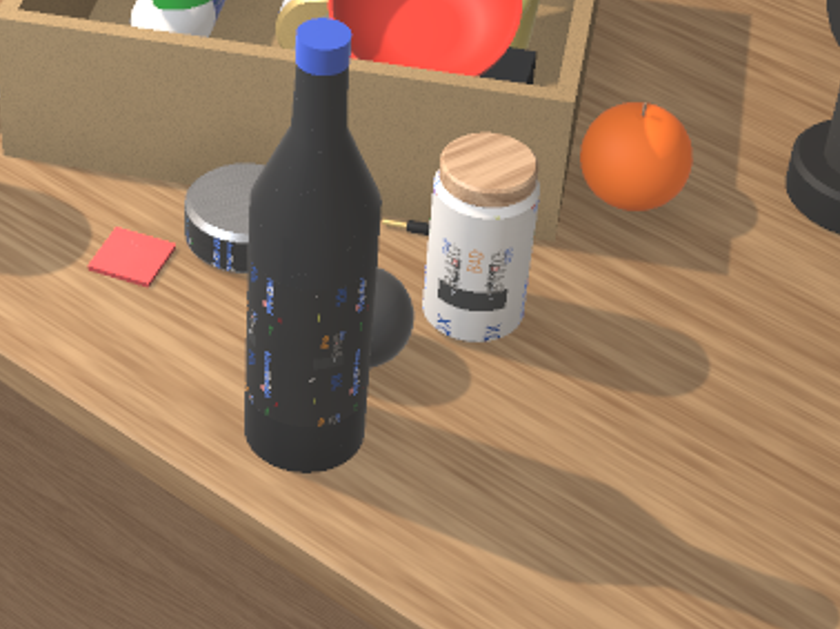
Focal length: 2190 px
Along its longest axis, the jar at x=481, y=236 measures 14cm.
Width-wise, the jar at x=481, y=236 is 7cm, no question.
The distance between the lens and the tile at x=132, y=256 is 158cm.
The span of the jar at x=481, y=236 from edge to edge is 7cm.
